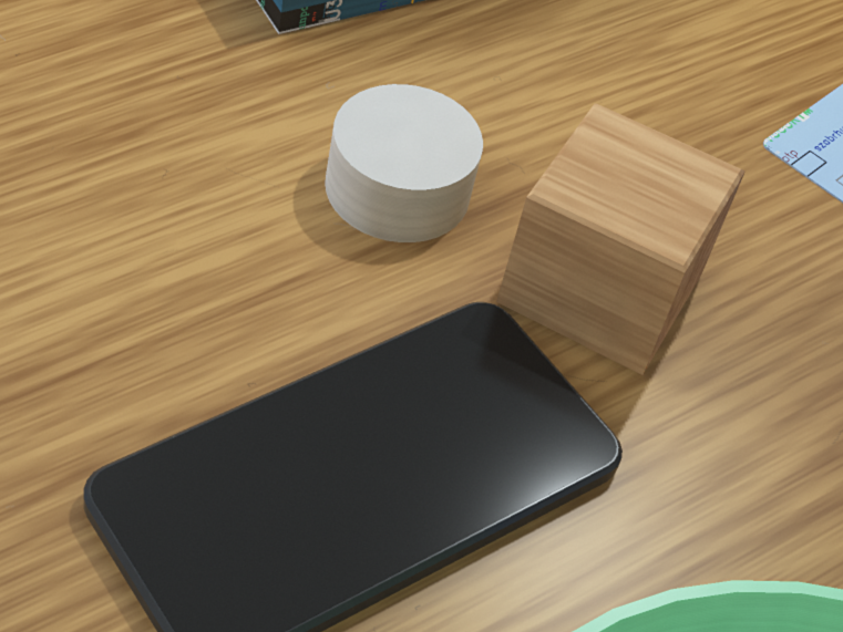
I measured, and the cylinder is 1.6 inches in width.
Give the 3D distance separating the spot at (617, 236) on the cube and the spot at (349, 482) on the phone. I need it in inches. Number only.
3.5
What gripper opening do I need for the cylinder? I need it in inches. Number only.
1.6
